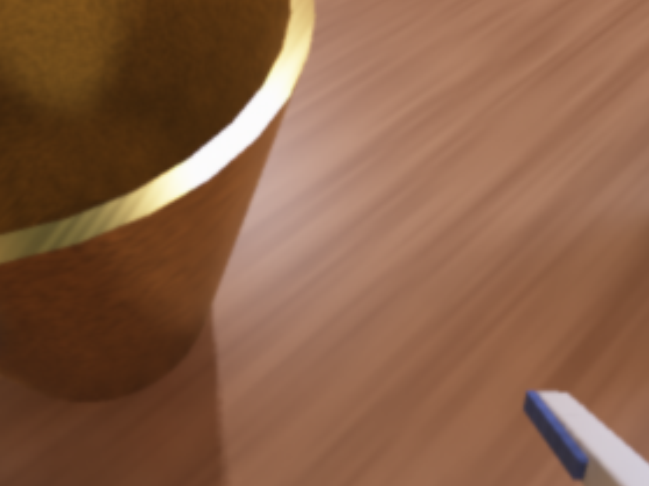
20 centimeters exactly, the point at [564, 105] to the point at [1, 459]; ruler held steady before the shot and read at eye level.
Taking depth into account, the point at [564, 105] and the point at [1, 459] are 20 centimeters apart.
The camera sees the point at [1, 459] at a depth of 11.9 centimeters.
